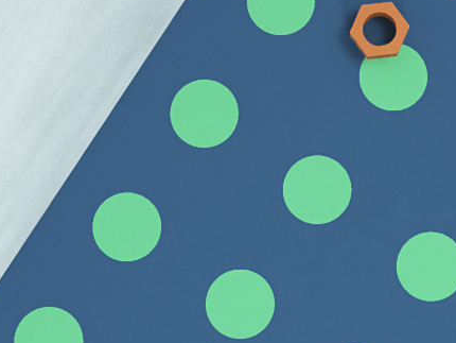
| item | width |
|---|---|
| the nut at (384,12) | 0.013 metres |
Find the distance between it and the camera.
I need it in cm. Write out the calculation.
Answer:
Actual span = 1.3 cm (as stated)
Opposite edges: (356, 20), (403, 41)
Span in the image = √((403 - 356)² + (41 - 20)²) = 51 px
Focal length ≈ 1820 px
Distance from the camera = focal length × actual span / span in the image = 1820 × 1.3 / 51 = 46.4 cm
